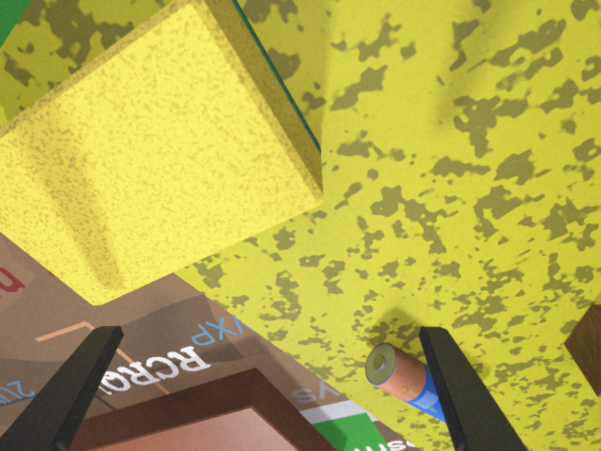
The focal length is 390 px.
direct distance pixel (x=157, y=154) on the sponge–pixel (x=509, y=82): 10.5 centimetres.
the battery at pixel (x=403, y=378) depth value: 17.7 centimetres.
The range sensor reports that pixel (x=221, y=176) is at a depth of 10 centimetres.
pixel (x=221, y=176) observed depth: 10 centimetres.
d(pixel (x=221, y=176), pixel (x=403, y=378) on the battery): 13.2 centimetres.
